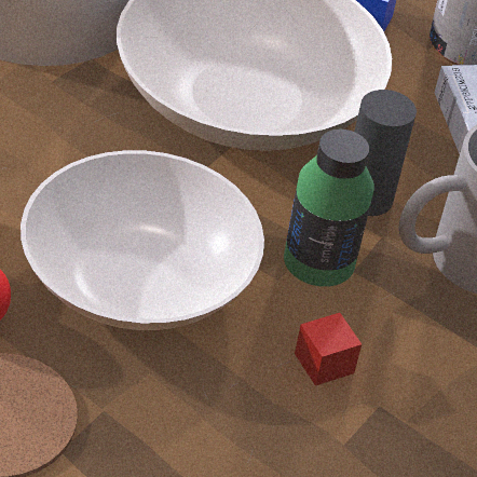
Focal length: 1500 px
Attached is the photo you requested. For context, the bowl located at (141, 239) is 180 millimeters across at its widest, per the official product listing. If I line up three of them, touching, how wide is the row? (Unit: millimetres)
540 millimeters
